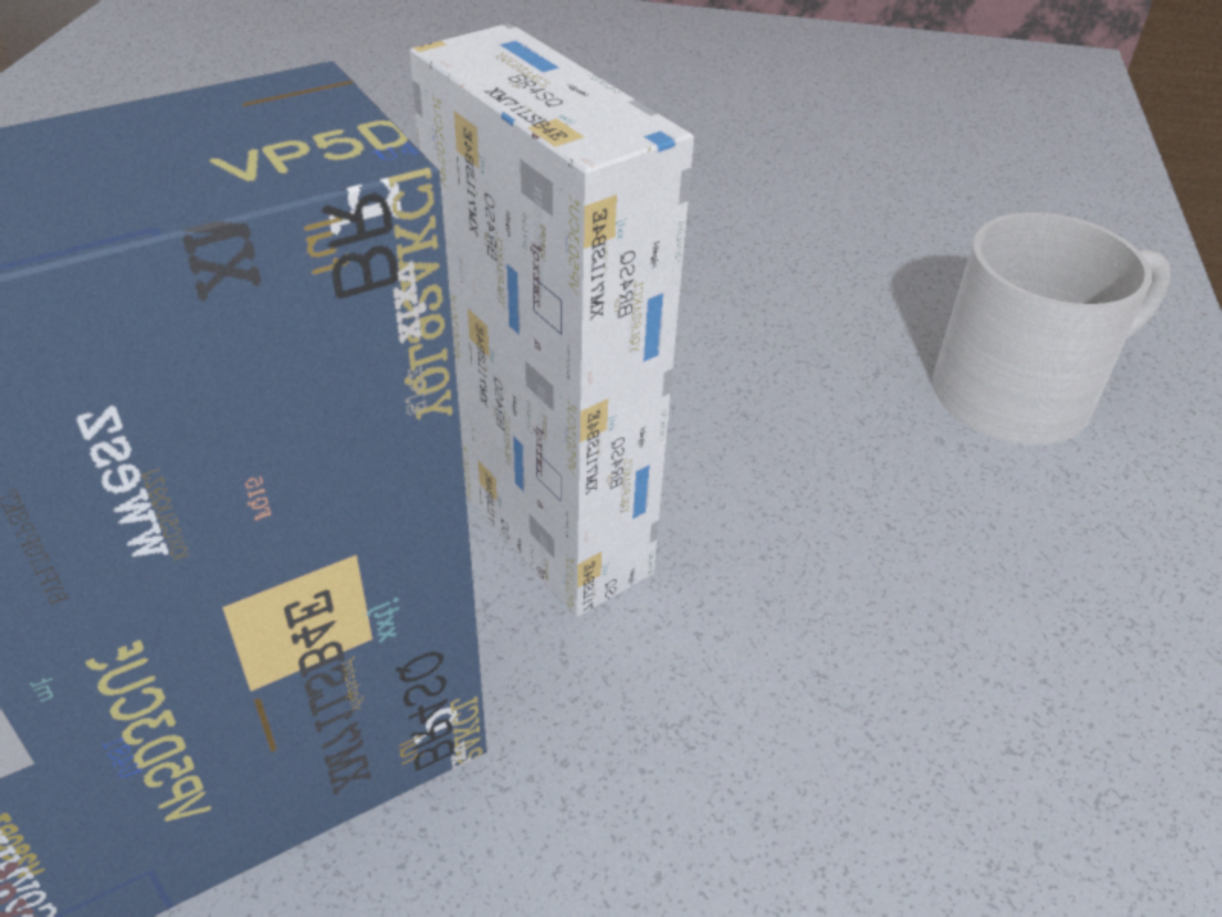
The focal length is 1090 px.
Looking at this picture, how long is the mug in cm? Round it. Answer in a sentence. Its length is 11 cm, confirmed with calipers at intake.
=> It's 11 cm long.
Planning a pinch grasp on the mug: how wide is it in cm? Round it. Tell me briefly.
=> 7 cm
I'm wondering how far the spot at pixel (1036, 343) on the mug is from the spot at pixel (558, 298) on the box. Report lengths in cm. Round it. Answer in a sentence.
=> It comes to 25 cm.
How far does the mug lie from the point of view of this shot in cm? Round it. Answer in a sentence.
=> The depth is 48 cm.
